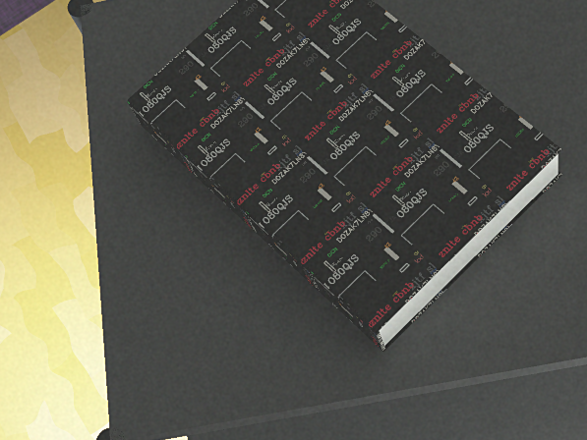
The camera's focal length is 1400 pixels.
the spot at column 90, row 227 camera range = 158.8 cm
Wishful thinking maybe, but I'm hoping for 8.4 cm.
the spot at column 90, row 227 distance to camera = 158.8 cm
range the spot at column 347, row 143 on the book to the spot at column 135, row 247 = 14.8 cm
